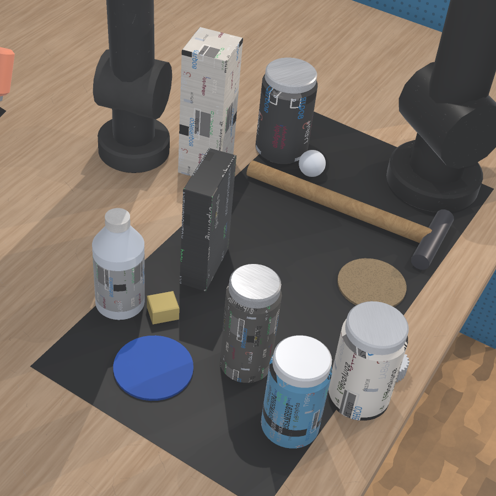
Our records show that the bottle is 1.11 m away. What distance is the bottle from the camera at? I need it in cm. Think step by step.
Distance from the camera ≈ 111.0 cm (your figure)
So the depth is 111.0 cm.
